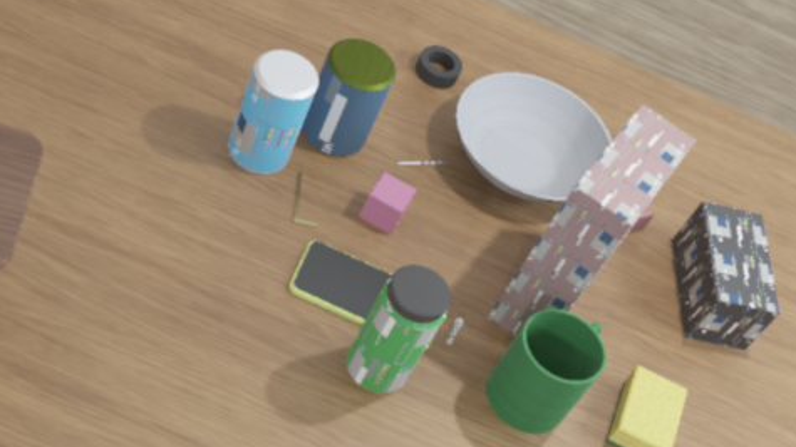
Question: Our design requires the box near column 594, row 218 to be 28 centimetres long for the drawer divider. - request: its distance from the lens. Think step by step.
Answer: Real span ≈ 25.7 cm
Endpoints: (509, 333), (667, 120)
Apparent span = √((667 − 509)² + (333 − 120)²) = 265 px
Focal length ≈ 1410 px
Depth = focal length × real span / apparent span = 1410 × 25.7 / 265 = 136.7 cm
